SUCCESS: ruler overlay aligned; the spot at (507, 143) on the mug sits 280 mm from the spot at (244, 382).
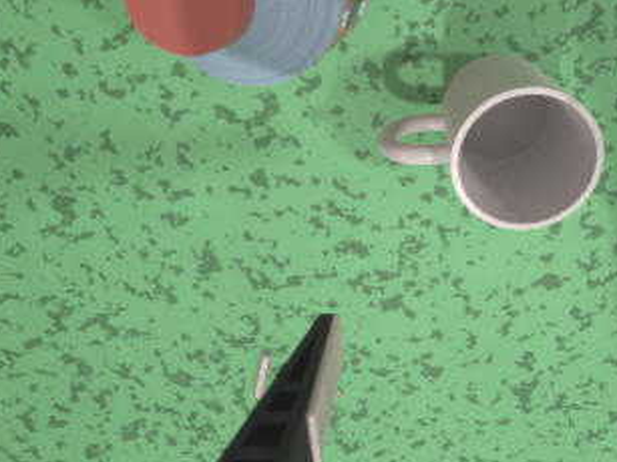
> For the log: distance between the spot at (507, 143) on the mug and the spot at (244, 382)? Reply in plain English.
Straight-line distance, the spot at (507, 143) on the mug to the spot at (244, 382): 280 mm.
